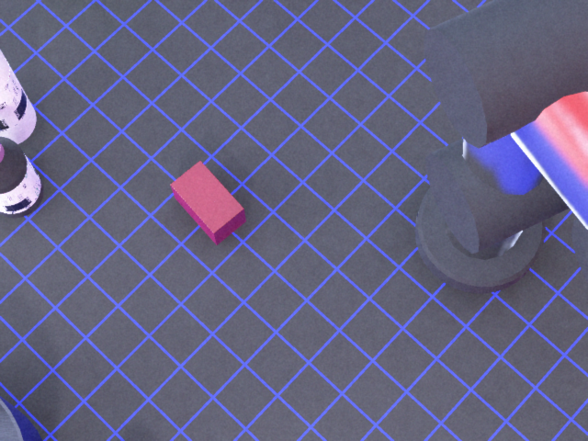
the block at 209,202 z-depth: 112 cm.
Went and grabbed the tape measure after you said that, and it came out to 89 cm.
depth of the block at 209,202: 89 cm.
